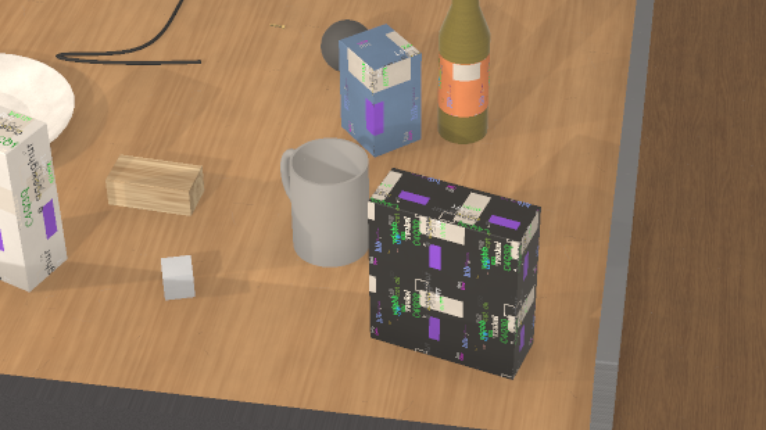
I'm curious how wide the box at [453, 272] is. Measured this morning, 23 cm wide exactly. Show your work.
Actual size = 23.0 cm (as stated)
No estimate is needed, so the answer is 23.0 cm.
